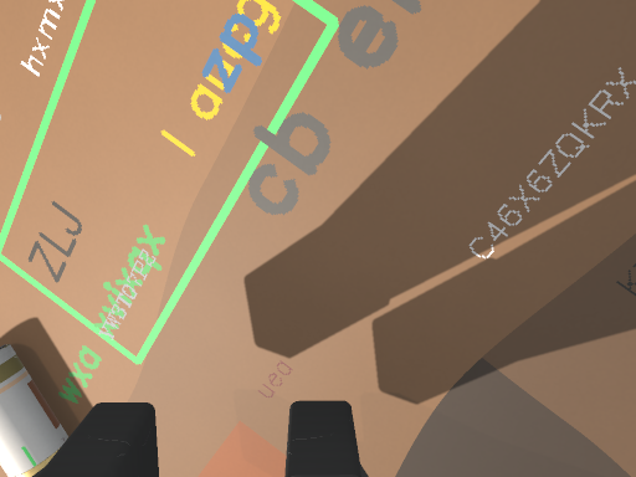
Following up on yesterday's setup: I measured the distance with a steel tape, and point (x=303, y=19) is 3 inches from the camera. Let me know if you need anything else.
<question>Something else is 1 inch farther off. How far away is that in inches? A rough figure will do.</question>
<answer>4 inches.</answer>
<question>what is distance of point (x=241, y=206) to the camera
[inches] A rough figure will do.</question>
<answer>Around 3 inches.</answer>
